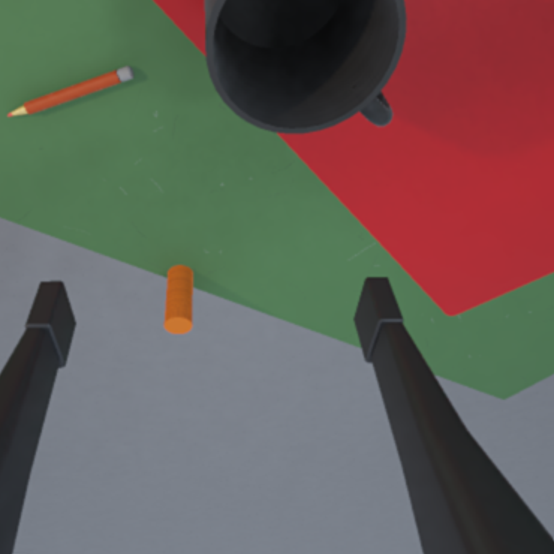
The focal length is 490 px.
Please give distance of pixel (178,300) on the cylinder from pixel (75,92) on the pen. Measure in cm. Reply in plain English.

My estimate is 17.8 centimetres.

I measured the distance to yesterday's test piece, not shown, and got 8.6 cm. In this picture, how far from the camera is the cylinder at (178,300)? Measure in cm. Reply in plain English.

Close to 38.8 centimetres.

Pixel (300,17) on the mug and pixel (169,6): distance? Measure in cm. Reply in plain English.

Close to 7.4 centimetres.

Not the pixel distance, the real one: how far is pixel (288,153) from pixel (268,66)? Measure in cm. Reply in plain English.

approx 8.7 centimetres

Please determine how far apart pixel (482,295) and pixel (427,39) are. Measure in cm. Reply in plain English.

Approximately 27.3 centimetres.

